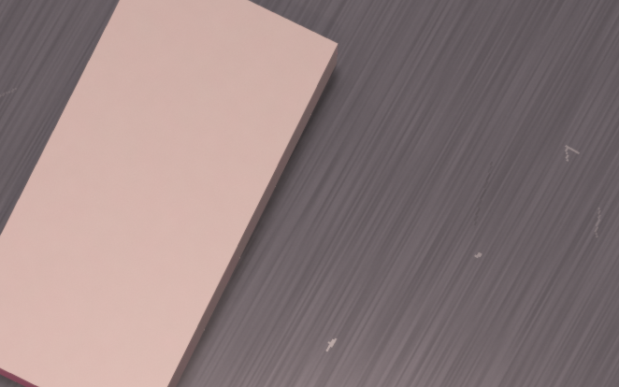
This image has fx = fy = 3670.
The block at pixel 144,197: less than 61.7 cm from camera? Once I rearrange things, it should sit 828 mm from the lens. no
